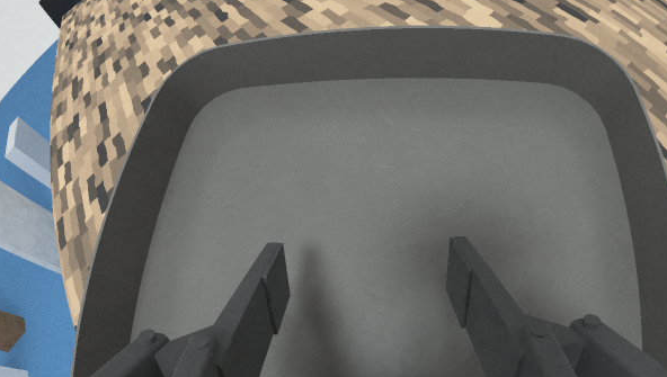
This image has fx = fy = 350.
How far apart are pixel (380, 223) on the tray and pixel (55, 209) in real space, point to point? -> 26.3 cm
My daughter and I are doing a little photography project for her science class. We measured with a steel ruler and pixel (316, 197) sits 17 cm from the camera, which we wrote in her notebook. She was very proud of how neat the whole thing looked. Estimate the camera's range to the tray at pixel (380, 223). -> 15.7 cm
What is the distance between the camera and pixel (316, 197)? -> 17 cm
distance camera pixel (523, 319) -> 7 cm
